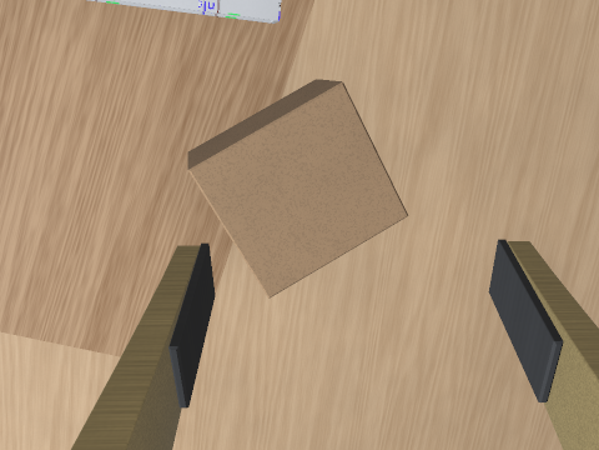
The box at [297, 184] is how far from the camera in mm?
238 millimetres
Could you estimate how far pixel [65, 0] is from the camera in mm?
251 millimetres
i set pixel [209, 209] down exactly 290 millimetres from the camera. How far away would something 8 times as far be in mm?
2320 millimetres
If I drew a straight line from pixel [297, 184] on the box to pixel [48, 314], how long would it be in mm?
147 millimetres
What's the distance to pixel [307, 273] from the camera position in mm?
252 millimetres
